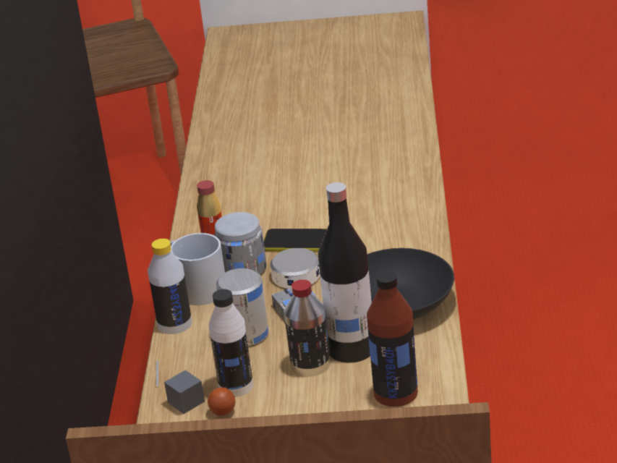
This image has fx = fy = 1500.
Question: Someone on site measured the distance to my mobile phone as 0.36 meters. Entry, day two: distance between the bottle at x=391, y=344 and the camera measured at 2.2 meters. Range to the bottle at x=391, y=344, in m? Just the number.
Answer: 2.2

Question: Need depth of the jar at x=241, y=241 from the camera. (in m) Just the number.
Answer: 2.55

